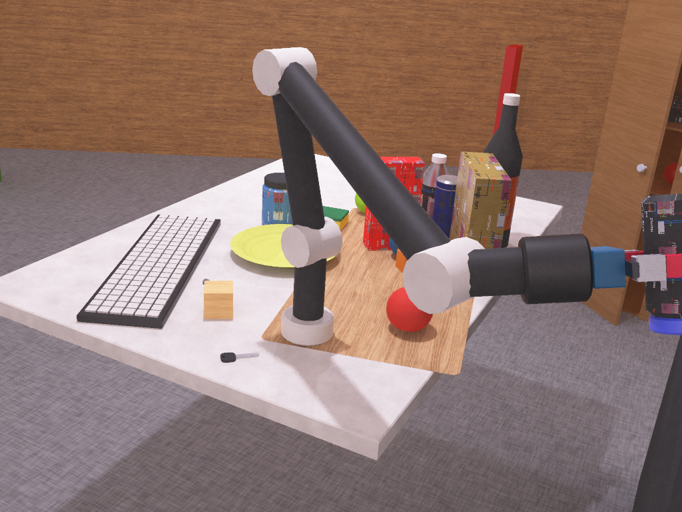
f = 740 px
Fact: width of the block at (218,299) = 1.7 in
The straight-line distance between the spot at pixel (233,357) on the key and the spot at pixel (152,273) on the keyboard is 11 in.
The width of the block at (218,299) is 1.7 in.
